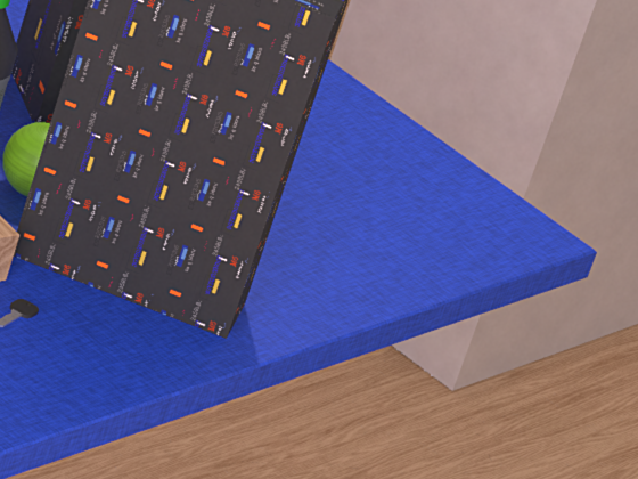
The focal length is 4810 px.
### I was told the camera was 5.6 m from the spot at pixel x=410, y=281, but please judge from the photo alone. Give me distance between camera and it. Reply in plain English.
Maybe 4 m.

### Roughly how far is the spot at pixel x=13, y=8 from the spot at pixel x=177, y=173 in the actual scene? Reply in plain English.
Around 0.5 m.

